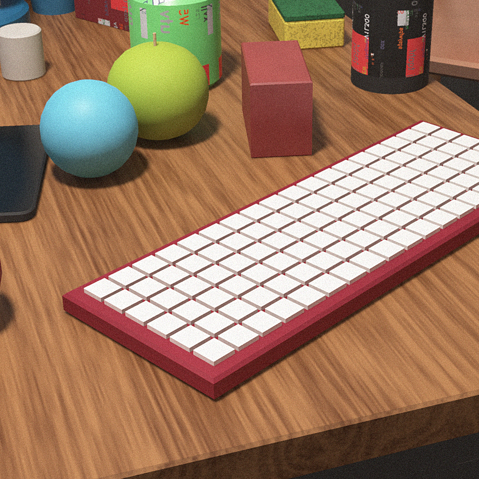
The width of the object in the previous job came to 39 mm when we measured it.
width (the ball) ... 71 mm.
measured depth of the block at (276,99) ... 841 mm.
